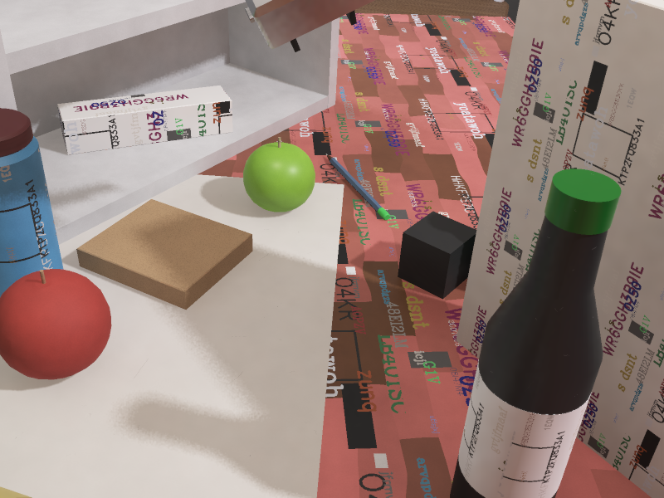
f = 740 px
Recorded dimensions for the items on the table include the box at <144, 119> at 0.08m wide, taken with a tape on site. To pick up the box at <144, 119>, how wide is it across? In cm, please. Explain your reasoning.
Real size = 8.0 cm (as stated)
Answer: 8.0 cm
